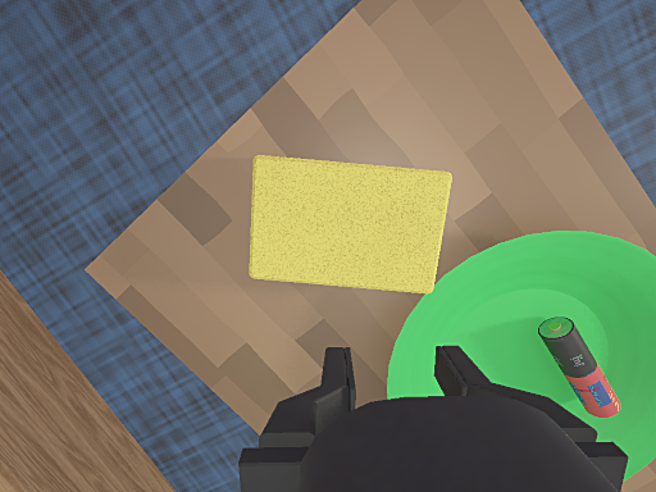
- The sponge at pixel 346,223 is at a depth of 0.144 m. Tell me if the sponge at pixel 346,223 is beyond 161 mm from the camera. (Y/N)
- N
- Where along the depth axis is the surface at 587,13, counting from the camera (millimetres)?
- 149 mm
